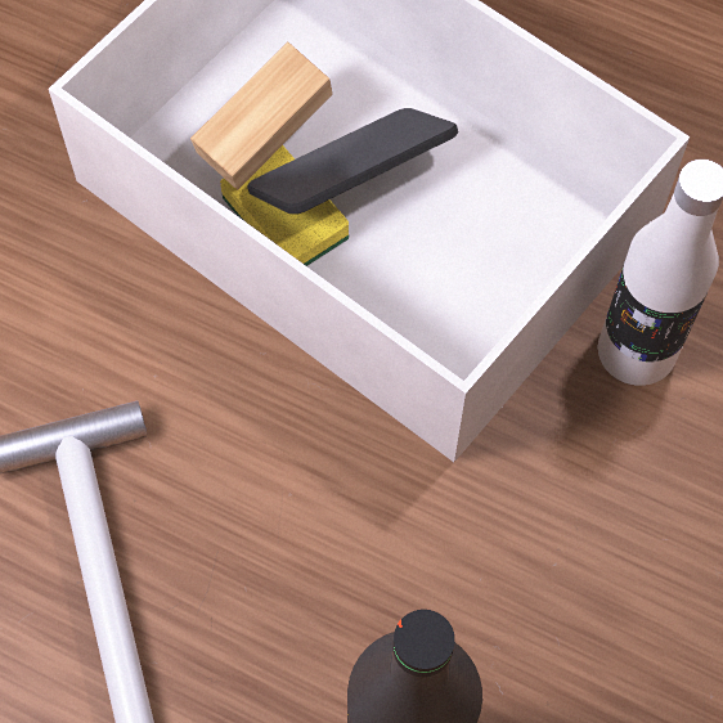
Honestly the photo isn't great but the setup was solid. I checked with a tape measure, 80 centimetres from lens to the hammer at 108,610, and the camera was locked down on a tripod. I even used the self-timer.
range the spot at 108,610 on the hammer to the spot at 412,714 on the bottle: 24.2 centimetres
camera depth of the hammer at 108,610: 80 centimetres
